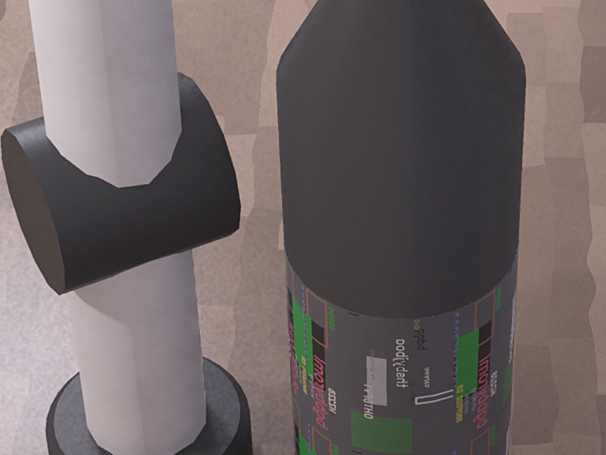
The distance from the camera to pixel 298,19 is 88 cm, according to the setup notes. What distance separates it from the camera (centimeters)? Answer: 88 cm
